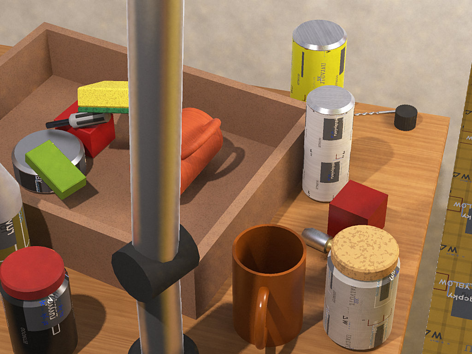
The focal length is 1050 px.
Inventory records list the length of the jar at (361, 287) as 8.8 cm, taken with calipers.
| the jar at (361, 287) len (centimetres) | 8.8 |
